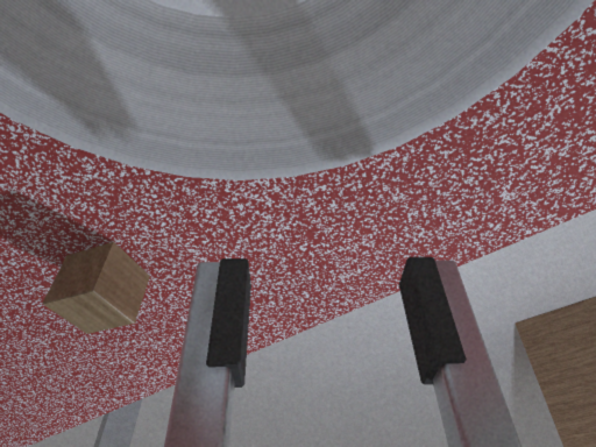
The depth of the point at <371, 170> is 140 mm.
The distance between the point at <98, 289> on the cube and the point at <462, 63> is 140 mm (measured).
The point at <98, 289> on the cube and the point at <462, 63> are 140 mm apart.
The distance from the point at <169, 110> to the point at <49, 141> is 53 mm.
